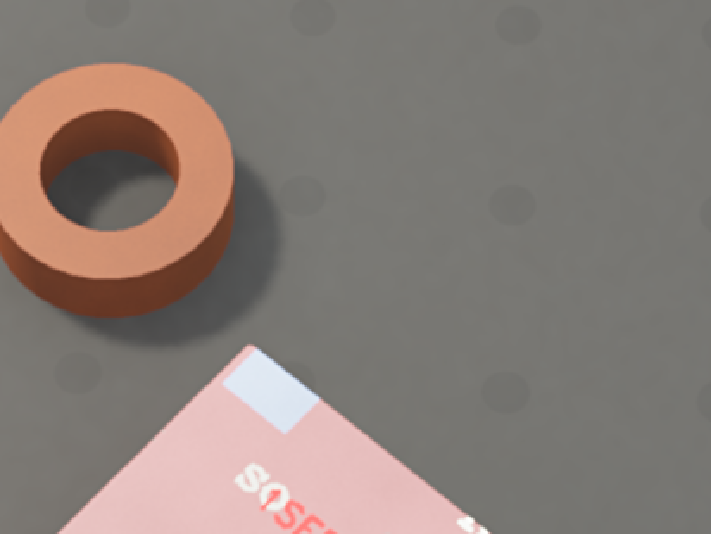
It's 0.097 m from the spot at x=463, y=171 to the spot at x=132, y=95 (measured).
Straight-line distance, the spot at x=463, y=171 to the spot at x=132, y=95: 0.097 m.
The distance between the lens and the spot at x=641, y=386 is 1.362 m.
